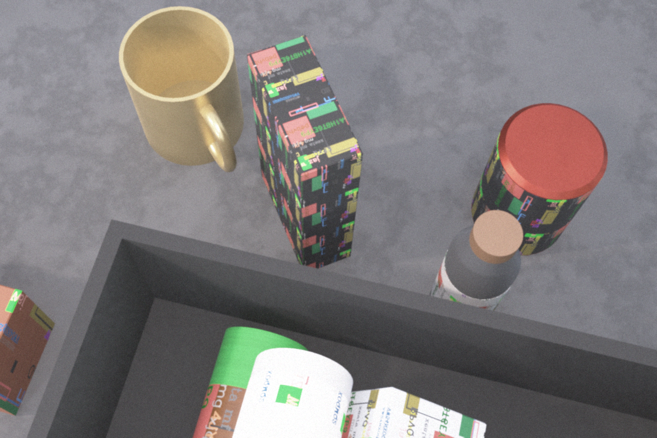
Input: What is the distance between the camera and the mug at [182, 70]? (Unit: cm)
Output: 67.4cm.
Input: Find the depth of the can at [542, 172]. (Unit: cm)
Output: 54.2cm.
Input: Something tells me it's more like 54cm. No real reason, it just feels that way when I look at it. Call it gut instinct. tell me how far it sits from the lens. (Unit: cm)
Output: 54.2cm.
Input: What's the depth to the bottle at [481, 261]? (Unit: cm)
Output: 50.4cm.
